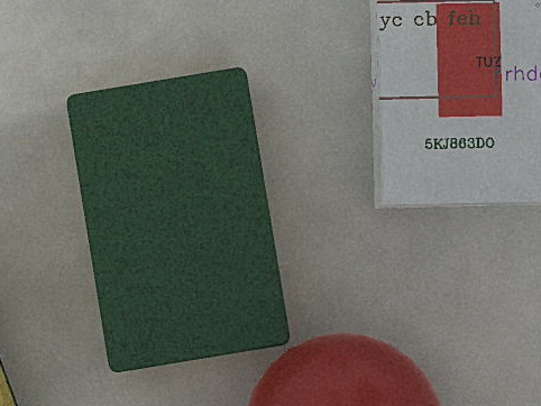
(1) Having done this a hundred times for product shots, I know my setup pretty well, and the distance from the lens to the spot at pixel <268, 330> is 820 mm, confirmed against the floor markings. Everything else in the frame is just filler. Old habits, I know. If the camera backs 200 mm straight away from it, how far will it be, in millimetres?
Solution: 1020 mm
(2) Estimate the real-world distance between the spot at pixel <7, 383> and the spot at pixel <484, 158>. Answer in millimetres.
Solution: 206 mm
